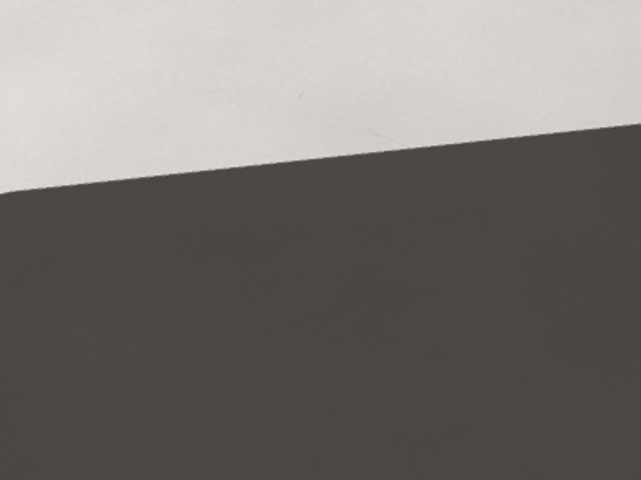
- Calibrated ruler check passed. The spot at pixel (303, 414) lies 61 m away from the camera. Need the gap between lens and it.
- It looks closer to 0.449 m, so I'd double-check that 61 m.
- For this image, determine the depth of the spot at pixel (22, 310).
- roughly 0.463 m
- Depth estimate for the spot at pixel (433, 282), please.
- roughly 0.469 m
